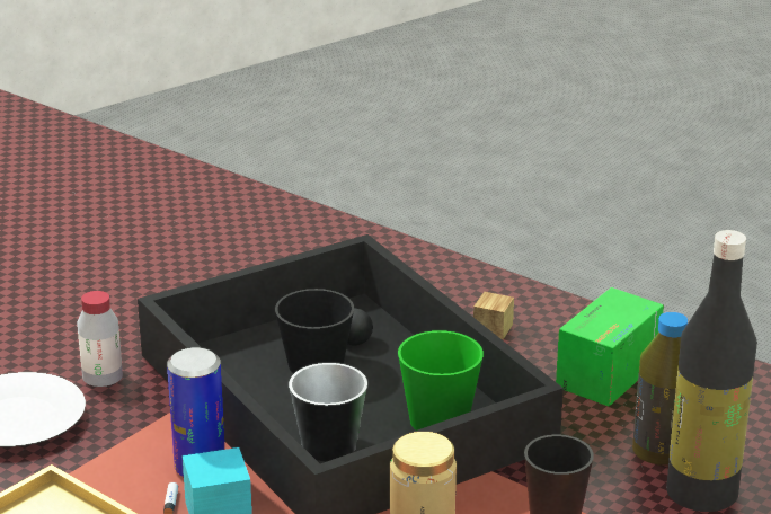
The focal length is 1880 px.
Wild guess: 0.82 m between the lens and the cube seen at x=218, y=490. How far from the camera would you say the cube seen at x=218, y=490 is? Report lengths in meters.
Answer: 1.85 m
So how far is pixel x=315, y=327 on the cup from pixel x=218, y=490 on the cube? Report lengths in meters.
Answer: 0.28 m
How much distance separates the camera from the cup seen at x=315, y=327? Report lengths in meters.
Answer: 2.07 m
